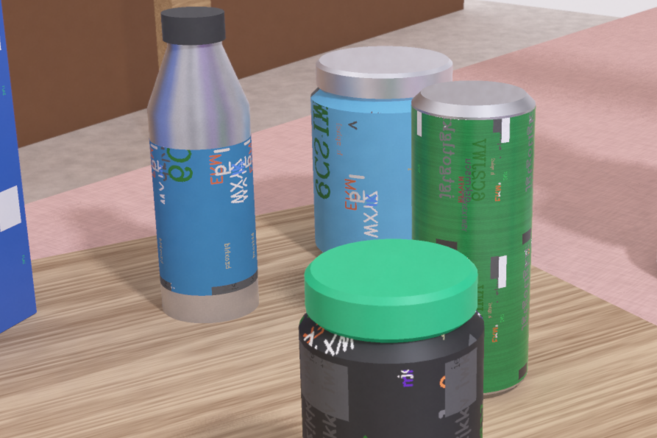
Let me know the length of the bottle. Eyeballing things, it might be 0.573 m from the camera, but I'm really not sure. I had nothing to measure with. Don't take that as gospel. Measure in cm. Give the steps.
Distance from the camera: about 64.1 cm
Opposite edges: (192, 7), (210, 322)
Span in pixels = sqrt((210 - 192)^2 + (322 - 7)^2) = 316 px
Focal length: about 1310 px
Real span = distance from the camera * span in pixels / focal length = 64.1 * 316 / 1310 = 15.5 cm
